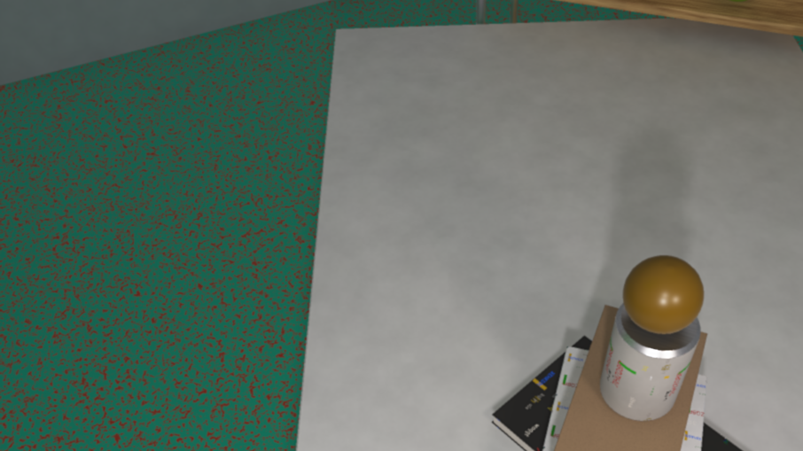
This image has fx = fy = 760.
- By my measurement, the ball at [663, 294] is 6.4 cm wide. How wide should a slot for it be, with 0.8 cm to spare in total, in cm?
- 7.2 cm
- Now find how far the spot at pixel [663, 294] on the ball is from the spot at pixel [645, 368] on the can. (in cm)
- 8.2 cm
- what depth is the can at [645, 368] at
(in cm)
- 67.3 cm
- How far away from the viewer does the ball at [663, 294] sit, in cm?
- 62.1 cm
